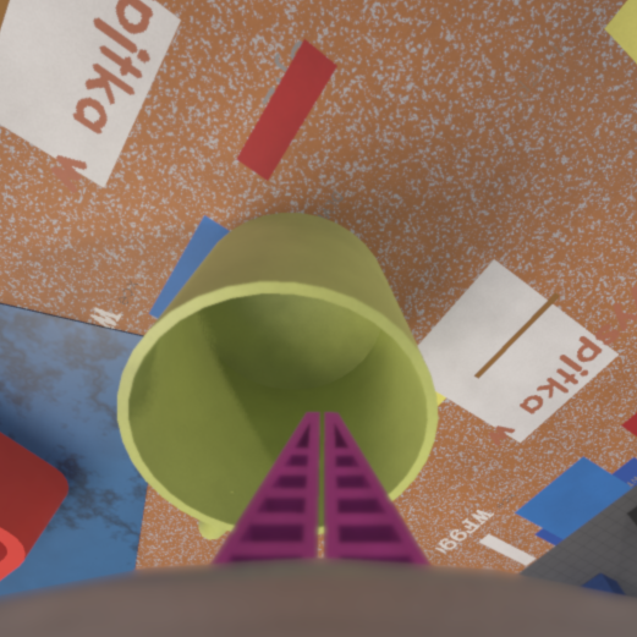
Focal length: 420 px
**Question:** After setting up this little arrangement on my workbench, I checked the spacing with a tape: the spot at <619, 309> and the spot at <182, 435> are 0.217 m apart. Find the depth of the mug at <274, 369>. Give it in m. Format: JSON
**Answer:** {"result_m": 0.218}

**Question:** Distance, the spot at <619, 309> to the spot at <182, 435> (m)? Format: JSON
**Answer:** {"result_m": 0.217}

